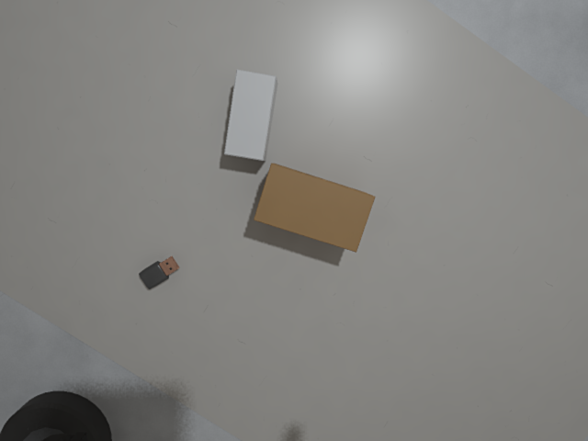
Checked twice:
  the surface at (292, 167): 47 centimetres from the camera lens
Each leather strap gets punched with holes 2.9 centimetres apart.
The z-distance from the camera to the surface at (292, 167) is 47 centimetres.
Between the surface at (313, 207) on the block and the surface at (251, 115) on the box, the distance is 10.2 centimetres.
